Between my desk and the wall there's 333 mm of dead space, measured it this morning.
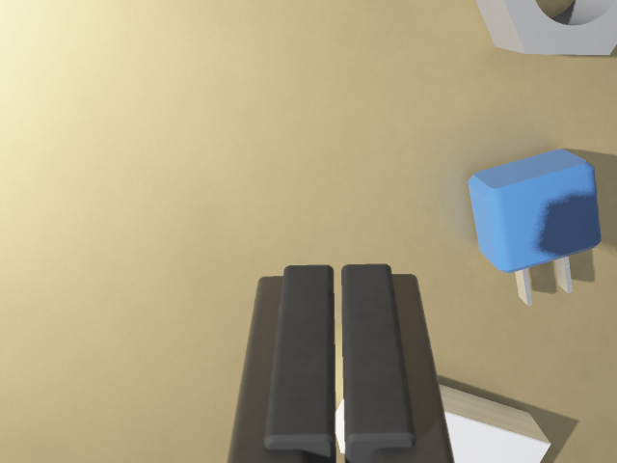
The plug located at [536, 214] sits 178 mm from the camera.
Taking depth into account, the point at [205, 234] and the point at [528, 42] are 99 mm apart.
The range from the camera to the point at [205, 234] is 190 mm.
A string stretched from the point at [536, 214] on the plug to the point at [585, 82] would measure 43 mm.
